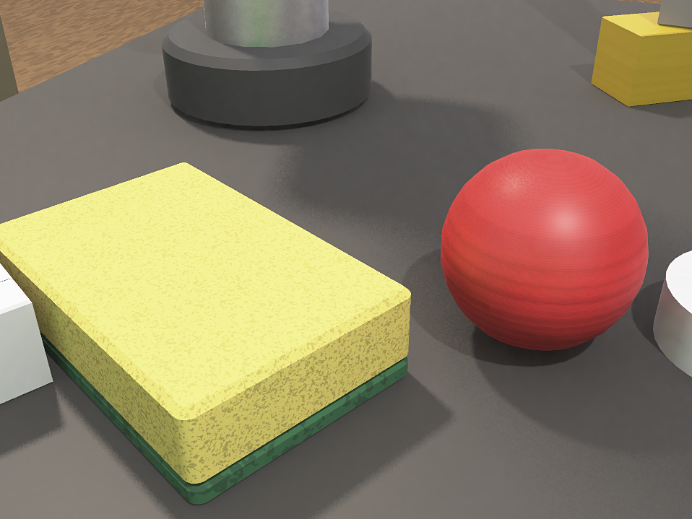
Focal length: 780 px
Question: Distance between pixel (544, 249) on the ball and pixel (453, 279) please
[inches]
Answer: 1.2 inches

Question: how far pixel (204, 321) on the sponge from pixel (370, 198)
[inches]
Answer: 5.3 inches

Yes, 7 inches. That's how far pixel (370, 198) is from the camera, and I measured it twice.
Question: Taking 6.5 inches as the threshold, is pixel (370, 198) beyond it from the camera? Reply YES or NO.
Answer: YES

